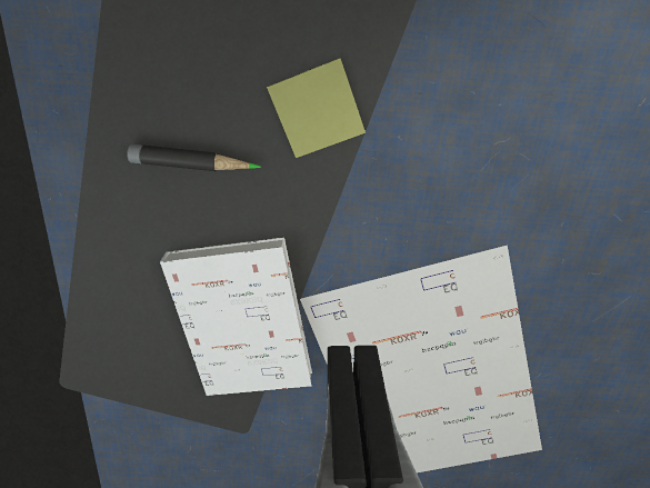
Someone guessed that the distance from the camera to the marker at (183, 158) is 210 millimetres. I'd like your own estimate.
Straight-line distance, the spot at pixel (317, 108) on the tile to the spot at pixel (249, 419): 381 millimetres.
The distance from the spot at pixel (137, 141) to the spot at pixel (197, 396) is 305 millimetres.
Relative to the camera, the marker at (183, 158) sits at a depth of 401 millimetres.
